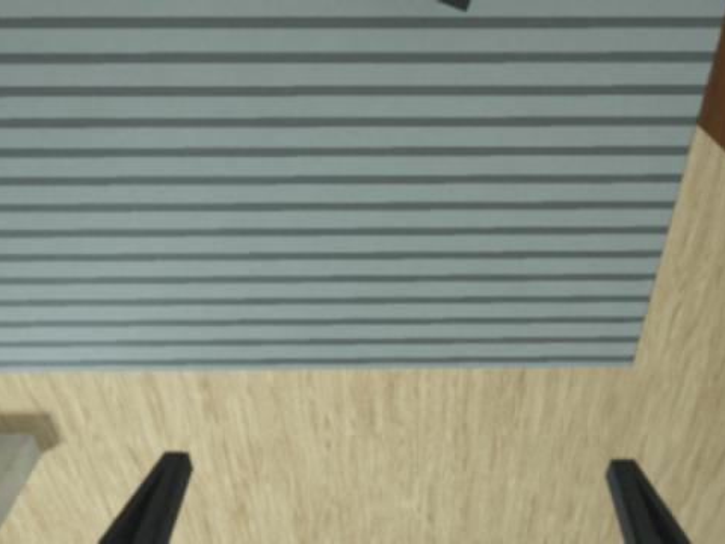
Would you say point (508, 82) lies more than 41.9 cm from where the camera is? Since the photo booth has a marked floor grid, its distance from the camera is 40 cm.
no
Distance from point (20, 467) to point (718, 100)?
I get 179.5 cm.
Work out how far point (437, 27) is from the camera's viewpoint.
The camera is 38.4 cm from point (437, 27).
